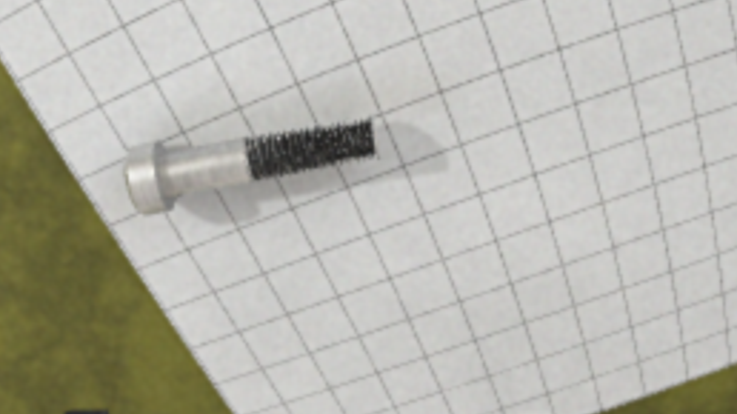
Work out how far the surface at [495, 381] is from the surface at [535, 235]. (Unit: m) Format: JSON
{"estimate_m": 0.056}
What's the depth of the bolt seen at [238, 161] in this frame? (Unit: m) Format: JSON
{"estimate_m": 0.199}
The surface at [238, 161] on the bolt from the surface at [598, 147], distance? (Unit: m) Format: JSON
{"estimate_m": 0.097}
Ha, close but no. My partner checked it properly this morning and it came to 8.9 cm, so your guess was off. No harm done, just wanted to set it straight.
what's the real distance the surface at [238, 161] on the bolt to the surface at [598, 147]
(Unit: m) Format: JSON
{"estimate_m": 0.089}
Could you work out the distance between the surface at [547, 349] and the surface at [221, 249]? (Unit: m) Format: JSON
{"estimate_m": 0.098}
